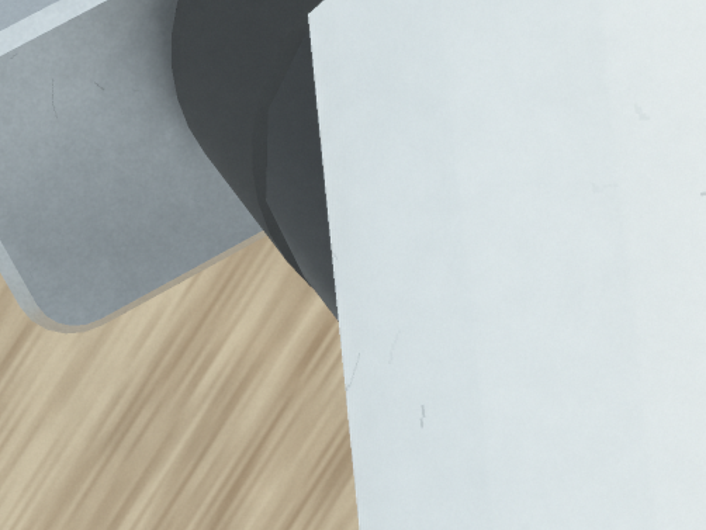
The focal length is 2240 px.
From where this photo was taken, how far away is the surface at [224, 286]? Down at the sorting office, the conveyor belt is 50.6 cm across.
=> Roughly 62 cm from the viewpoint.
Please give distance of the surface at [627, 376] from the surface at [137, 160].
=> Just about 15.6 cm.
